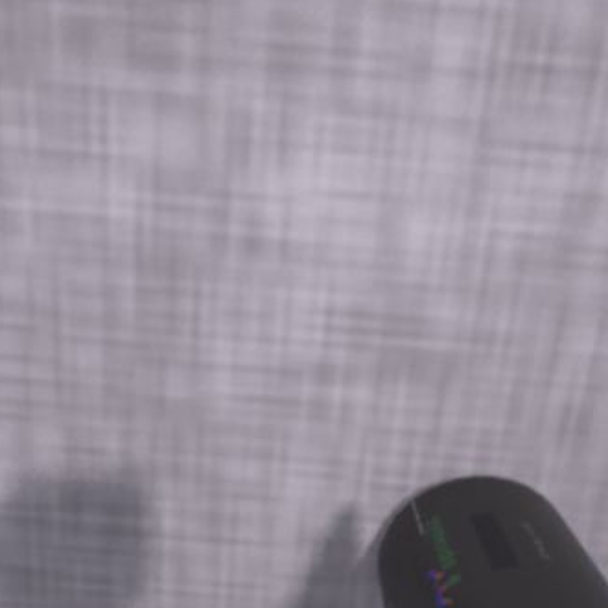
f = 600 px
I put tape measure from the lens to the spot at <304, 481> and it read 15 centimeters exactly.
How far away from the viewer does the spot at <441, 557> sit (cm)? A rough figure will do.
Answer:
The depth is 12 centimeters.
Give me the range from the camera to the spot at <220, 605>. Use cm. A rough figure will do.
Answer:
Depth: 16 centimeters.
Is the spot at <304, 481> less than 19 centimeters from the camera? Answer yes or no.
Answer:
Yes
